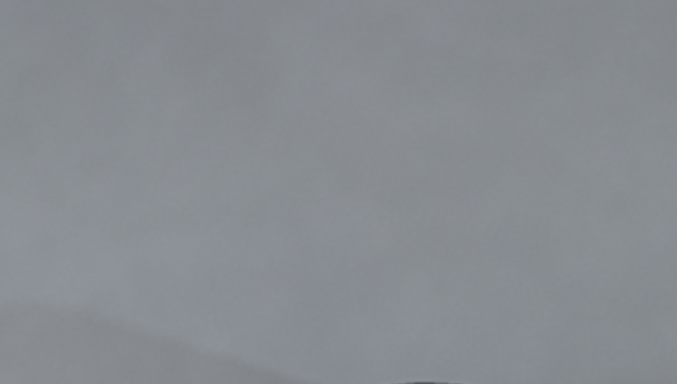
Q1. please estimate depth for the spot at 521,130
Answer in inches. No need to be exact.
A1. Depth: 9in.

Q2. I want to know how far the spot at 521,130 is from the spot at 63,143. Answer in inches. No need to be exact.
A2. Somewhere around 5in.

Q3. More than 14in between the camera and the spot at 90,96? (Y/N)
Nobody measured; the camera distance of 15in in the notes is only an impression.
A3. N.

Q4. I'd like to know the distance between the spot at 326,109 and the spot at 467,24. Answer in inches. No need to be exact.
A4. I'd say 2in.

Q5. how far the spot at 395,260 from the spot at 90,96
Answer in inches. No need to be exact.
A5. That's roughly 4in.

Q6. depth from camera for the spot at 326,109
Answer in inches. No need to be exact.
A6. The depth is 9in.

